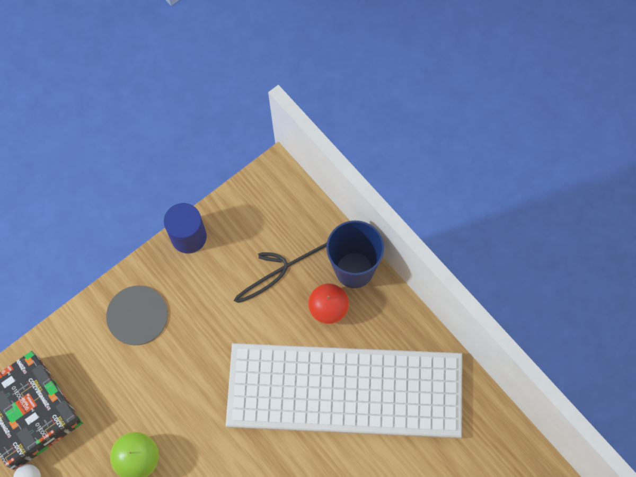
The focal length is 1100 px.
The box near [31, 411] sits 1.64 m from the camera.
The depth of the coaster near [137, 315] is 1.74 m.
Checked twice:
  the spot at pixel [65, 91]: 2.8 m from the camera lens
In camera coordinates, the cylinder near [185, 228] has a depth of 1.69 m.
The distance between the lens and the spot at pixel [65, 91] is 2.8 m.
